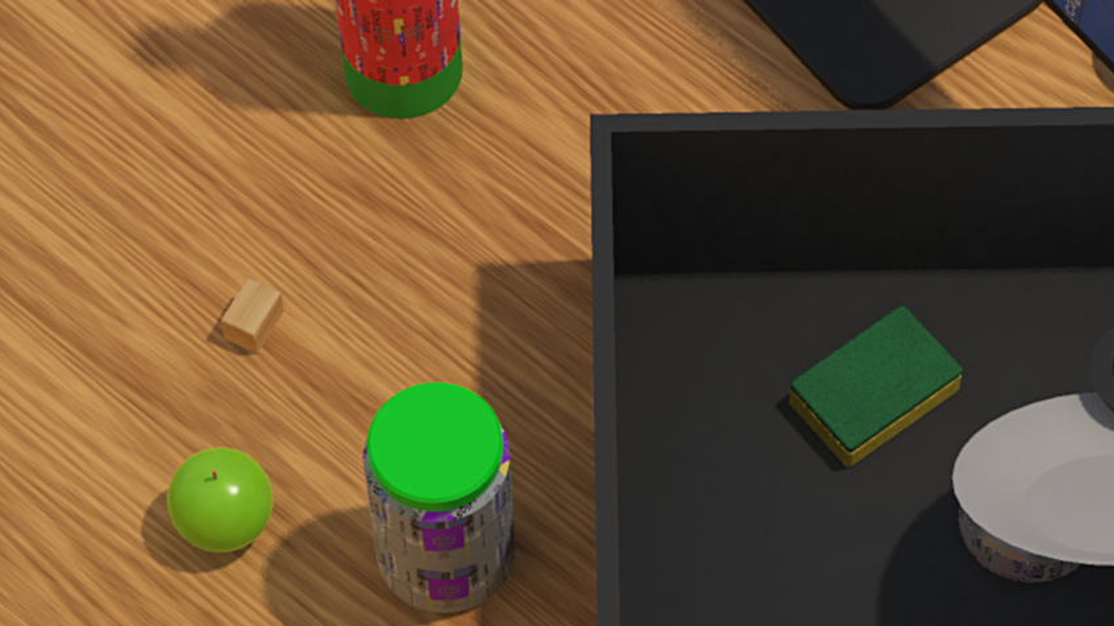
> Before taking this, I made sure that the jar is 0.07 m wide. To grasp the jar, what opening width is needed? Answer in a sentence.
The physical width of the jar comes out to 0.07 m.
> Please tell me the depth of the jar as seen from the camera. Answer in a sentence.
The depth of the jar is 1.78 m.
